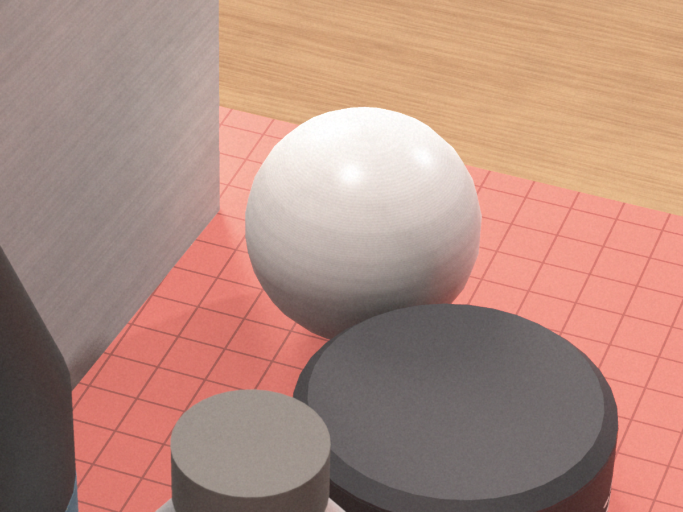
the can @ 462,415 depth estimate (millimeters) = 676
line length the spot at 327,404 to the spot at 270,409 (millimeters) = 179
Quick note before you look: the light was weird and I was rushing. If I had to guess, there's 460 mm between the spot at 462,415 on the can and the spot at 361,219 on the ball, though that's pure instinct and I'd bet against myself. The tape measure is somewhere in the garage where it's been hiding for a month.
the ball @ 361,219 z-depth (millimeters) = 707
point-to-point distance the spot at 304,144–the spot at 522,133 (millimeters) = 1467
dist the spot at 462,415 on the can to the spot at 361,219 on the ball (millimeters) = 65
